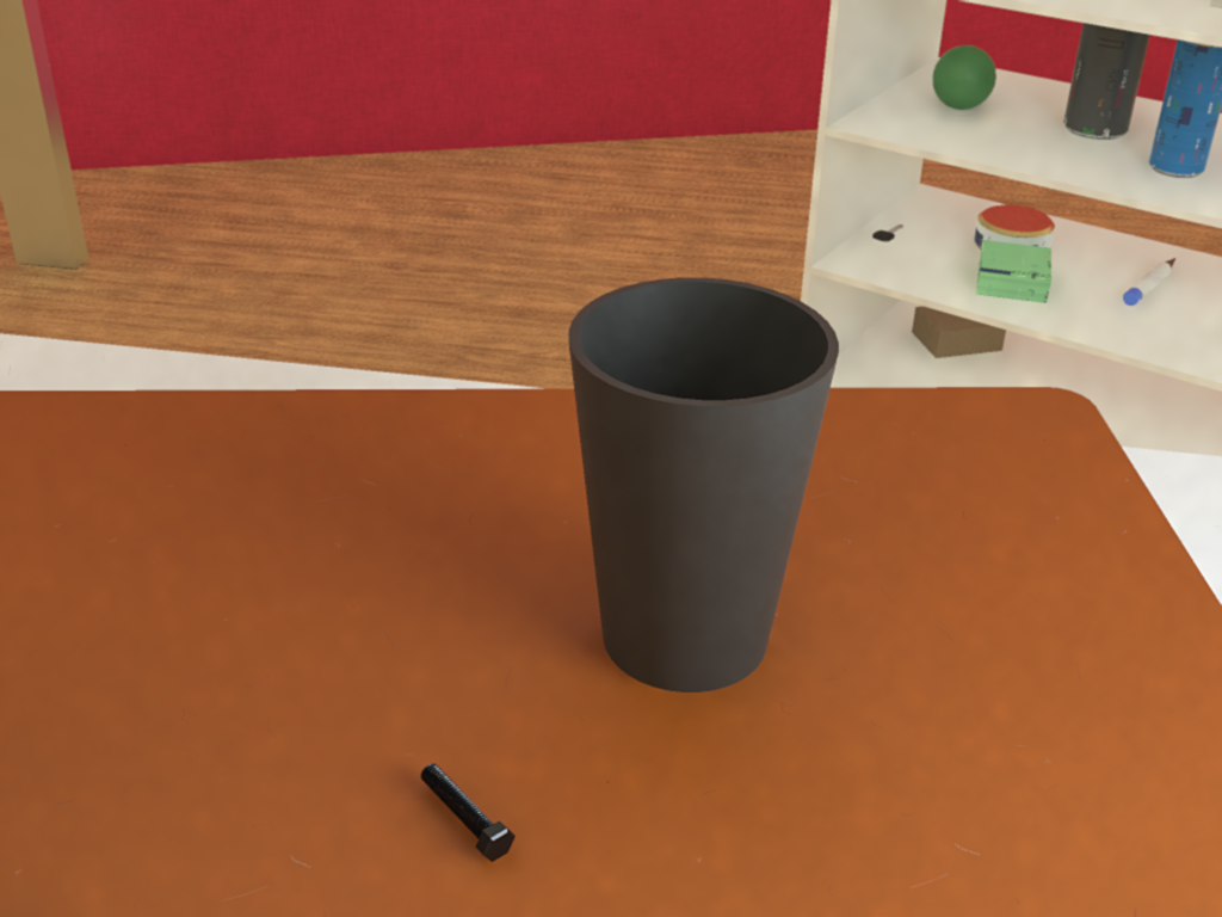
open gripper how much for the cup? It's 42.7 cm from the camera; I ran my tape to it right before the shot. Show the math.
Distance ≈ 42.7 cm, as given
Endpoints: (581, 455), (800, 509)
Size in pixels = √((800 - 581)² + (509 - 455)²) = 226 px
Focal length ≈ 1410 px
Actual size = distance · size in pixels / focal length = 42.7 · 226 / 1410 = 6.8 cm
